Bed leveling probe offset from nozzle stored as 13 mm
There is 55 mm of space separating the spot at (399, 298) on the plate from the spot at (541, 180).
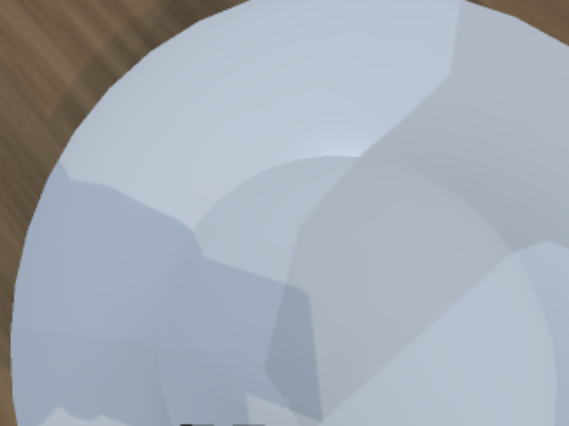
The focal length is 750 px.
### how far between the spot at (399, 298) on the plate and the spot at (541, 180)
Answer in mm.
I get 55 mm.

